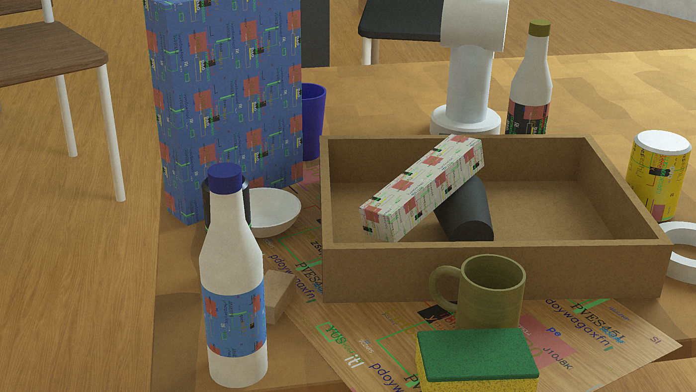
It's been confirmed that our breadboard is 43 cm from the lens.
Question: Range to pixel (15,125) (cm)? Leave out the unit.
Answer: 281.2

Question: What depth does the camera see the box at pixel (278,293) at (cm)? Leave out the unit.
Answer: 86.9

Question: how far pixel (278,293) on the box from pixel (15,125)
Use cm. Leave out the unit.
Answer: 228.1

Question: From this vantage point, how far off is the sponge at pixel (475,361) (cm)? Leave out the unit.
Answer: 75.4

